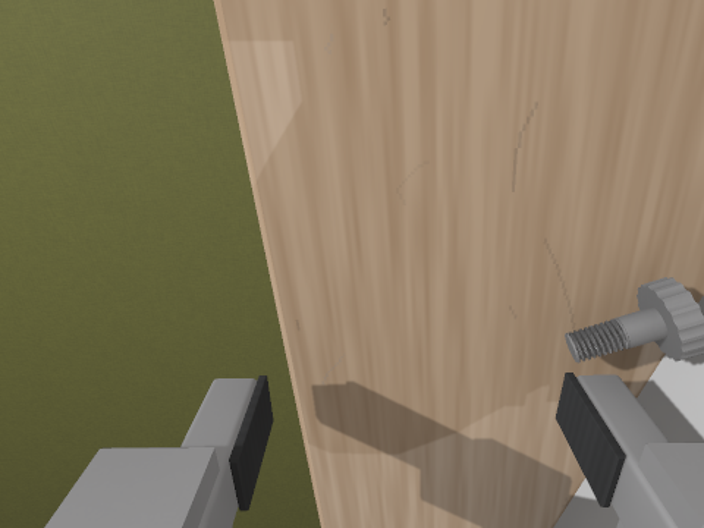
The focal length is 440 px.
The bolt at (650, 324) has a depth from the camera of 3.9in.
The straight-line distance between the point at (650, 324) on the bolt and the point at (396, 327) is 2.4in.
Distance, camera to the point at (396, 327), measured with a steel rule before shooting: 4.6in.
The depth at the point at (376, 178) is 3.9in.
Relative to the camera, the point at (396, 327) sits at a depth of 4.6in.
